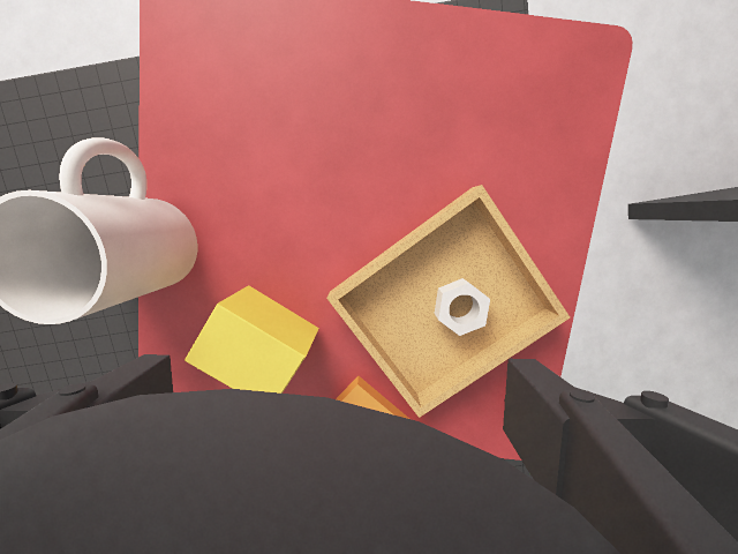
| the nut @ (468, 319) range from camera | 30.1 cm |
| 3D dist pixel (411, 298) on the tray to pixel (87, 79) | 31.3 cm |
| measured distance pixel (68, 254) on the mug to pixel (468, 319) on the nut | 30.8 cm |
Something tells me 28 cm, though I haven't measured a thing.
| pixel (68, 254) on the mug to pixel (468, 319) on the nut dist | 30.8 cm |
